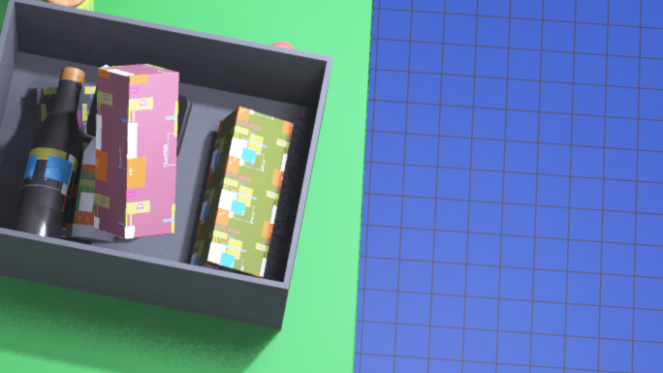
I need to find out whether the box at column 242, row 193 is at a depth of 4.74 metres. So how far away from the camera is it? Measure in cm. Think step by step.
Actual size ≈ 9.1 cm
Edges: (207, 184), (278, 198)
Size in pixels = √((278 - 207)² + (198 - 184)²) = 72 px
Focal length ≈ 3240 px
Distance = focal length · actual size / size in pixels = 3240 · 9.1 / 72 = 409.5 cm
